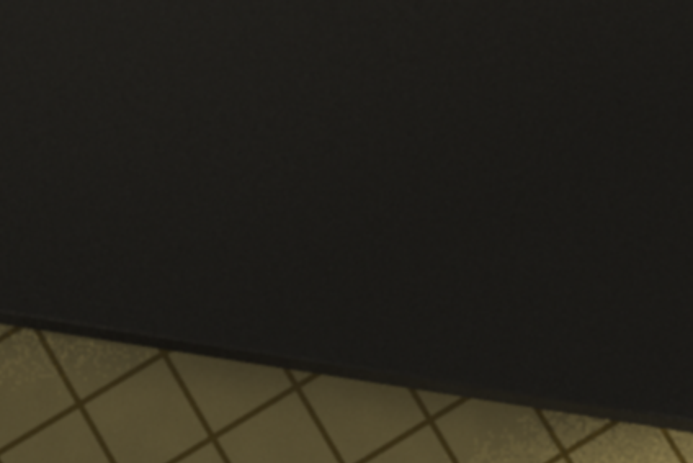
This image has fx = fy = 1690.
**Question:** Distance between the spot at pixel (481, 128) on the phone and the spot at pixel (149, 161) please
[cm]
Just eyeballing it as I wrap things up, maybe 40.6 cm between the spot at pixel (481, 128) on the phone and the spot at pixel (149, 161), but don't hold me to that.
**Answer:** 4.6

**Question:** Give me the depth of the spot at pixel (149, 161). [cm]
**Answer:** 23.5

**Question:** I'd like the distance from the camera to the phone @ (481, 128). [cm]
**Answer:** 23.5

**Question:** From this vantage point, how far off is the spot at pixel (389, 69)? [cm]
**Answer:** 23.6

